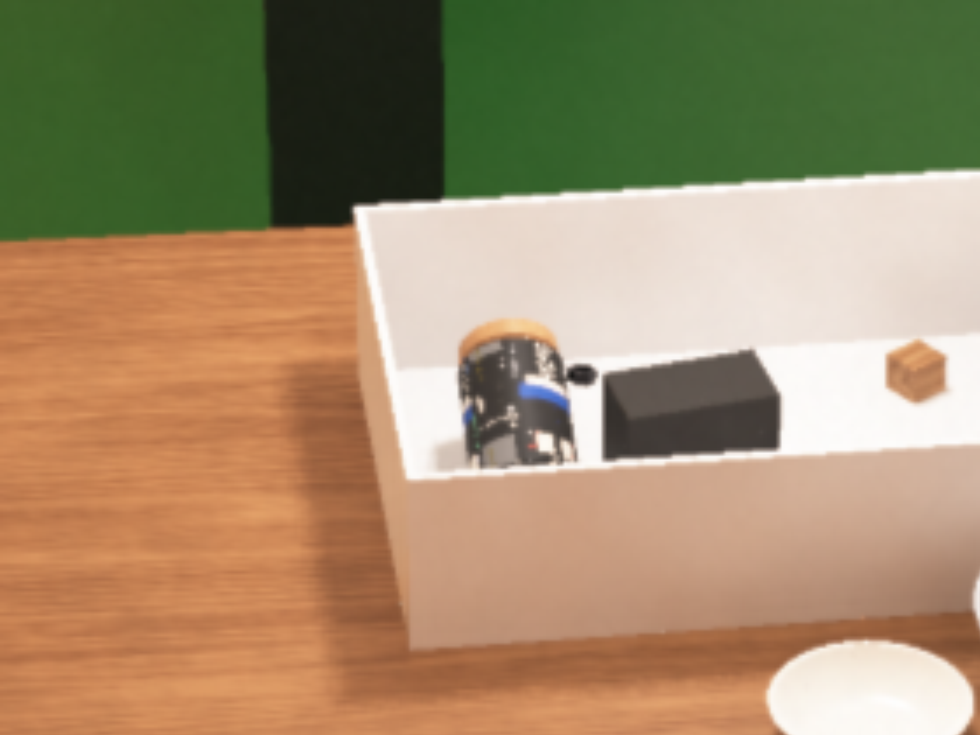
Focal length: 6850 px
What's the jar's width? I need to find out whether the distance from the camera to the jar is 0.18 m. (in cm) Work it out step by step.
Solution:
Distance from the camera ~ 409.5 cm
Opposite edges: (459, 402), (564, 388)
Apparent span = sqrt((564 - 459)**2 + (402 - 388)**2) = 106 px
Physical span = distance from the camera * apparent span / focal length = 409.5 * 106 / 6850 = 6.3 cm
